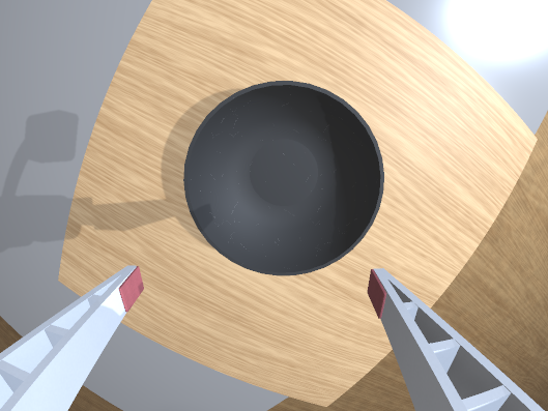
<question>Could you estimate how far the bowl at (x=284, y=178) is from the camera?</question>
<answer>0.246 m</answer>
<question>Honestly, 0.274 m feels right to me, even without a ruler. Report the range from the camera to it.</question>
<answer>0.246 m</answer>
